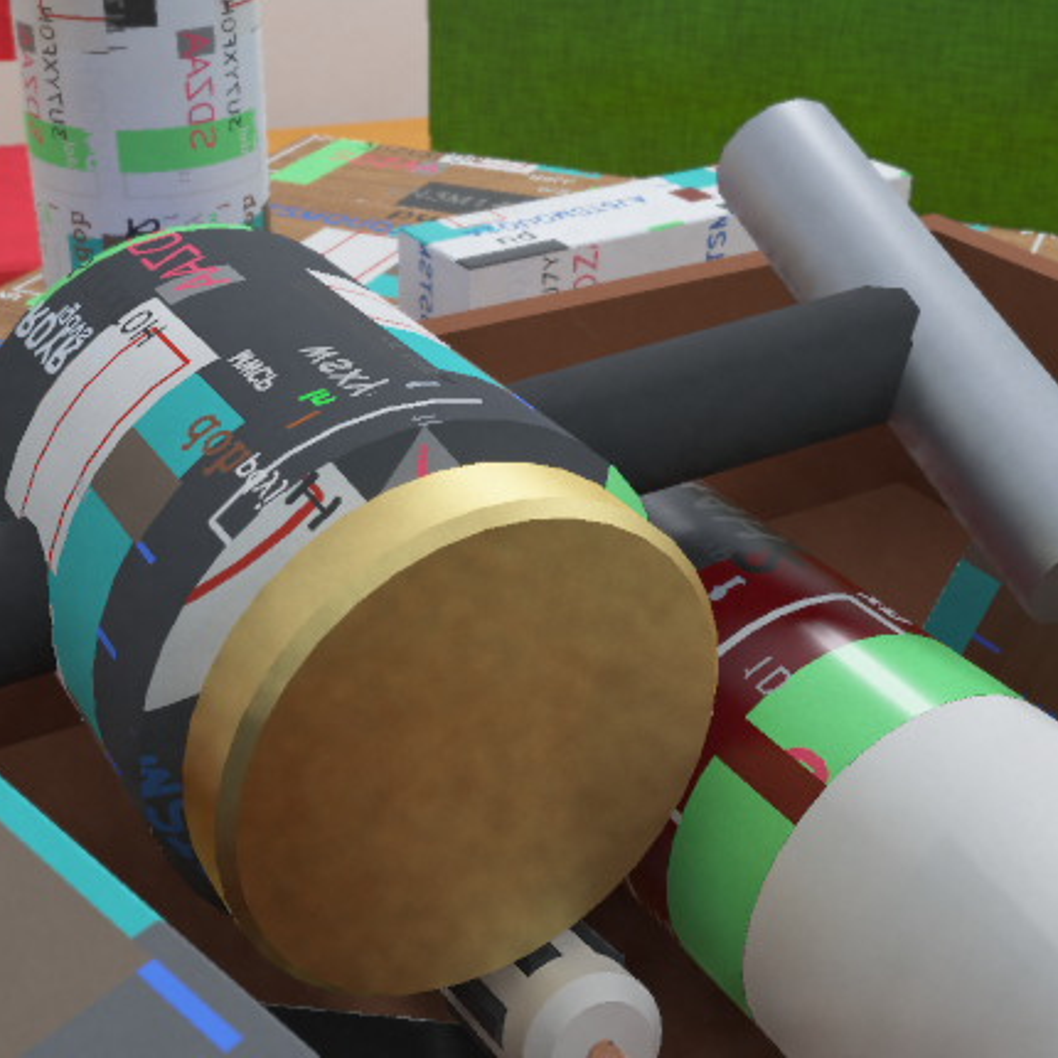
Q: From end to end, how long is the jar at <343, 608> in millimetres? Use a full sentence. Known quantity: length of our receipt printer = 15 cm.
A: The overall length of the jar at <343, 608> works out to 133mm.
